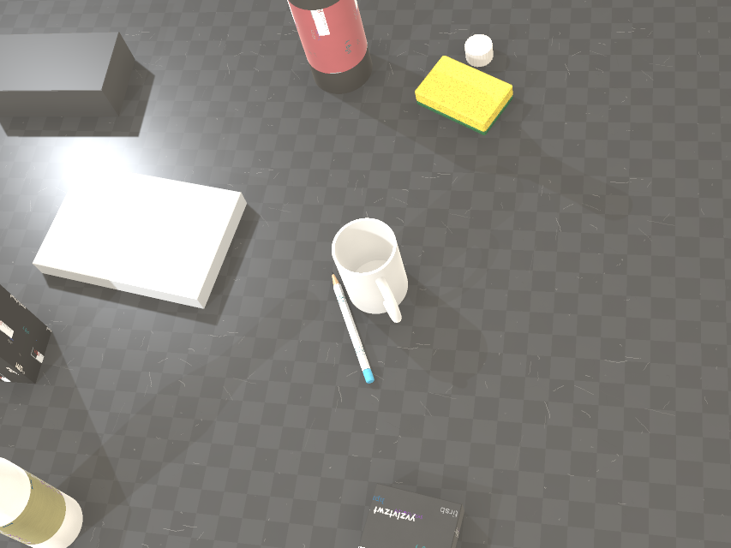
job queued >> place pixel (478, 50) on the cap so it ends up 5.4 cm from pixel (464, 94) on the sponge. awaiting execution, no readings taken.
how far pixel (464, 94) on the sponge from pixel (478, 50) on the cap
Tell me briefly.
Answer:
I get 7 cm.
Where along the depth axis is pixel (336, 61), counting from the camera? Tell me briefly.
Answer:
Estimated at 114.4 cm.
